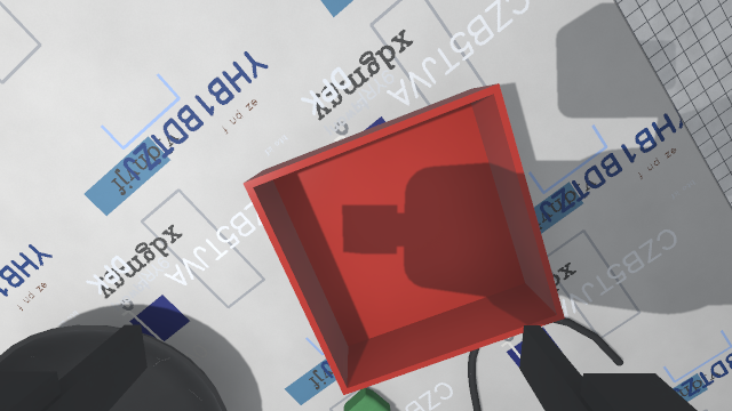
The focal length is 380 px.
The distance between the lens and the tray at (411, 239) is 235 millimeters.
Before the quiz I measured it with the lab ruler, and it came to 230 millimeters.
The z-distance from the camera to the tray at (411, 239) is 230 millimeters.
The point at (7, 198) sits 219 millimeters from the camera.
